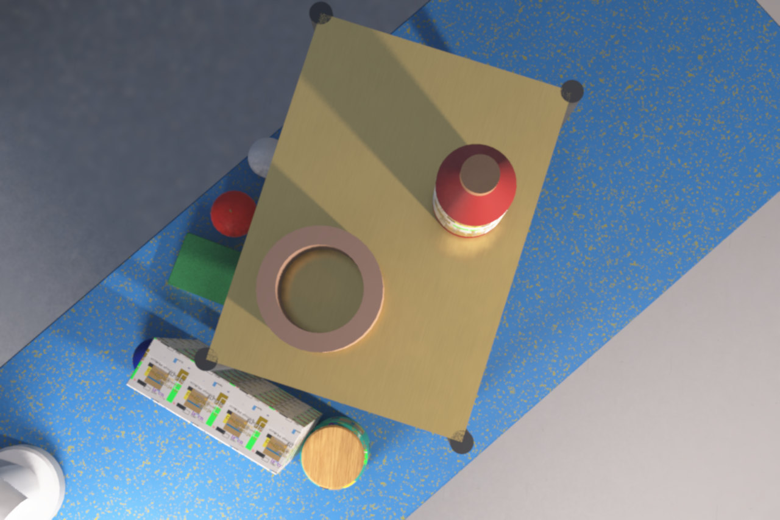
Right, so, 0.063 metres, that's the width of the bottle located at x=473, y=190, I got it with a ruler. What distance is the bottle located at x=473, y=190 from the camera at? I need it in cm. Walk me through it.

Physical size = 6.3 cm (given)
Endpoints: (435, 184), (513, 197)
Size in pixels = sqrt((513 - 435)^2 + (197 - 184)^2) = 79 px
Focal length ≈ 1200 px
Depth = focal length * physical size / size in pixels = 1200 * 6.3 / 79 = 95.7 cm
